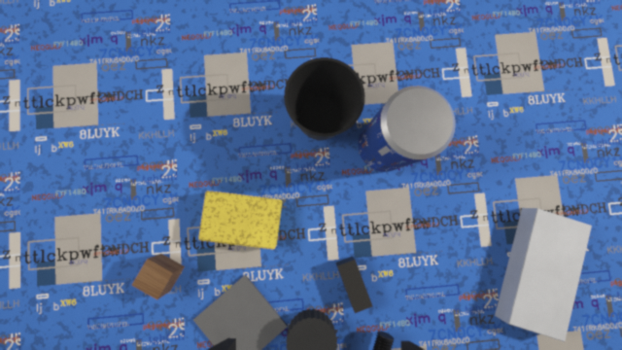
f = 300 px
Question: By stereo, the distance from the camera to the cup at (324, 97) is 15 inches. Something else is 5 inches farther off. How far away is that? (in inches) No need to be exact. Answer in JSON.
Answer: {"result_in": 20}

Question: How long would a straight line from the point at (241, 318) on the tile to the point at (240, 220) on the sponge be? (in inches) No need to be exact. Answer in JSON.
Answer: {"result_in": 5}

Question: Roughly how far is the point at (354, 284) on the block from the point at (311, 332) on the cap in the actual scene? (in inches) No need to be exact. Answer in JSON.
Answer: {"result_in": 3}

